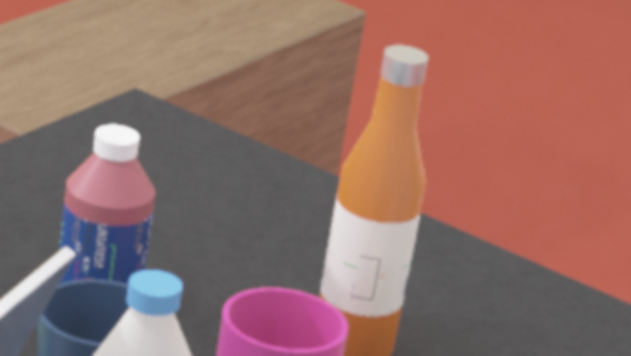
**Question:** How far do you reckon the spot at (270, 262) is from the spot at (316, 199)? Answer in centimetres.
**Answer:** about 13 centimeters

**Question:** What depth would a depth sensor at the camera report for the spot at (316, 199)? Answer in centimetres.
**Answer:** about 185 centimeters

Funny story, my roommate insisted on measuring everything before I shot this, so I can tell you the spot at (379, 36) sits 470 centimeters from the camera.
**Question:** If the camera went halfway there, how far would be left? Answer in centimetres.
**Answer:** 235 centimeters

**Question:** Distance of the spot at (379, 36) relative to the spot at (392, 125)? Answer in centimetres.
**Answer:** about 315 centimeters

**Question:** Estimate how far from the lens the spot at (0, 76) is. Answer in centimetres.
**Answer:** about 312 centimeters

